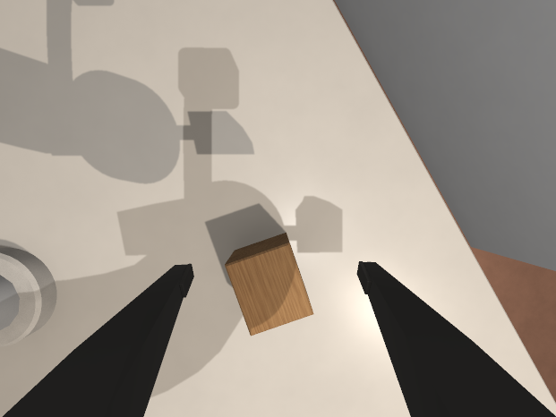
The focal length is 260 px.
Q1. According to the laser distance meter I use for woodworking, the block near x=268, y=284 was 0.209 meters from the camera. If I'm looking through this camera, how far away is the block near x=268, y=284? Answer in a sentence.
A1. You said it's 0.209 meters.

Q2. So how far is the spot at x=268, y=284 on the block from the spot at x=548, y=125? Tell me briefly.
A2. Straight line: 0.575 meters.

